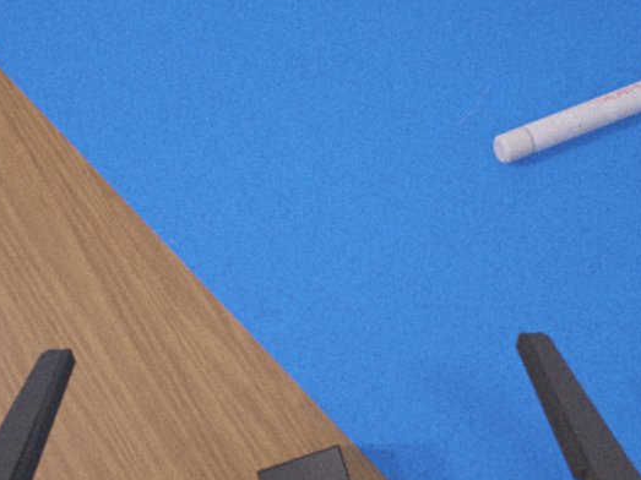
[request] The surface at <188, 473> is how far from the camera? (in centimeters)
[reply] 16.8
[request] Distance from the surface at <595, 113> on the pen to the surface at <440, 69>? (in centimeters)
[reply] 5.5
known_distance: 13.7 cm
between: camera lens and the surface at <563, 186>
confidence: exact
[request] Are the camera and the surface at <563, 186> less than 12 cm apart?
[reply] No.
